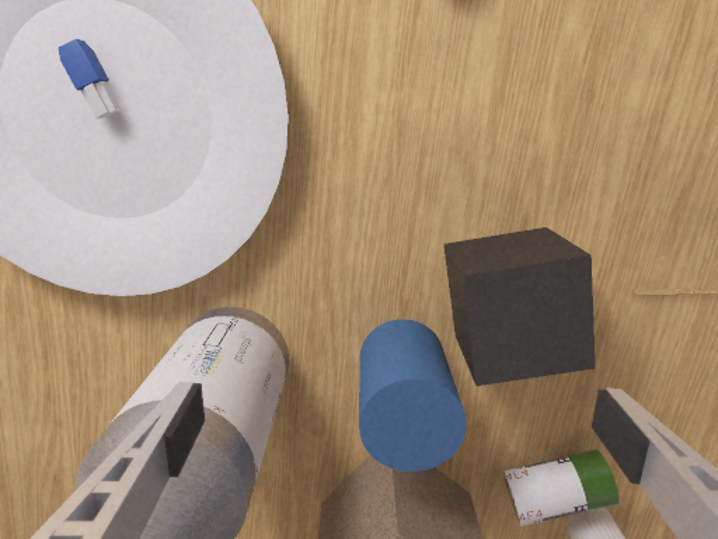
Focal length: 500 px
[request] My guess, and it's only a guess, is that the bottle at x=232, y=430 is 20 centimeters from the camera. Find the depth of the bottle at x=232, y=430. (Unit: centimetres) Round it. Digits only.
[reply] 21
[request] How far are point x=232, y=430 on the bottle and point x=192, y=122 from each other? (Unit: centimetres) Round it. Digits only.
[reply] 16
